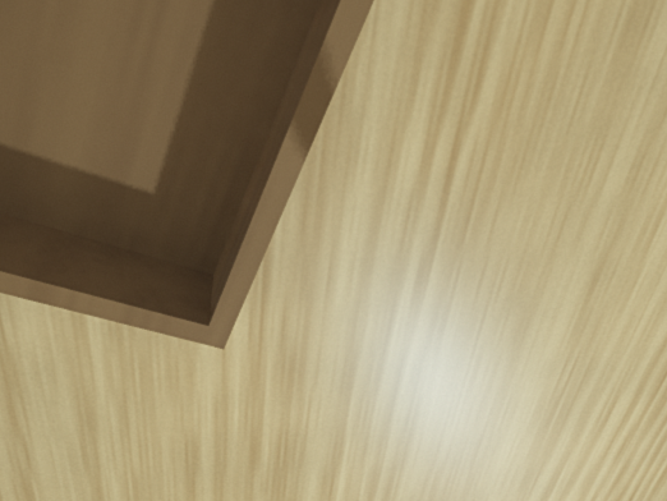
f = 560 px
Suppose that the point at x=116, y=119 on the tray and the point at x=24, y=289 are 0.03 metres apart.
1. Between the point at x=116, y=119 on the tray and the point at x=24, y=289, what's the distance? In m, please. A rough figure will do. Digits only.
0.03
